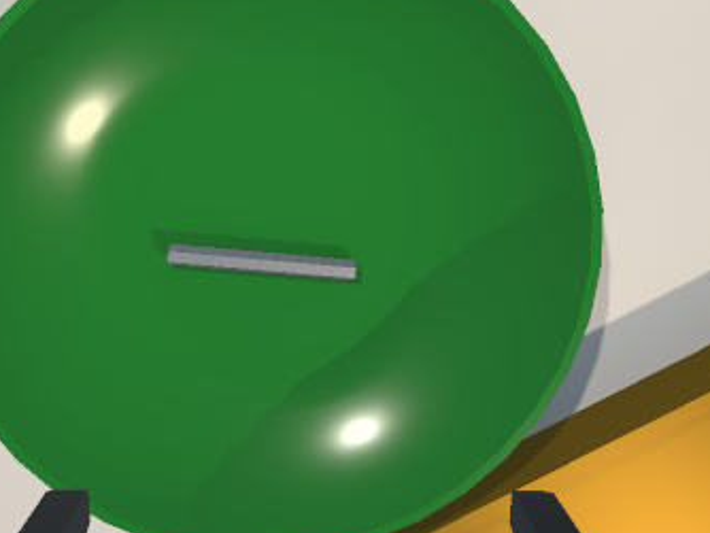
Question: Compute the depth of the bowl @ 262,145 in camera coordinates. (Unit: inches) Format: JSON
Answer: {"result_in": 8.2}

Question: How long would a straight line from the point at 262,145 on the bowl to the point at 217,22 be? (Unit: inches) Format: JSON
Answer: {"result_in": 1.5}

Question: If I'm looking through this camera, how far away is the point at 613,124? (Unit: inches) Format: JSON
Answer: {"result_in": 8.8}

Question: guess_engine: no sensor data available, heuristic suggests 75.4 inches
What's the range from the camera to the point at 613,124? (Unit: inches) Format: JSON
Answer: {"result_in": 8.8}

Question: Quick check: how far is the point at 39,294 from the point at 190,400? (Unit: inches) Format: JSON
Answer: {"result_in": 2.2}

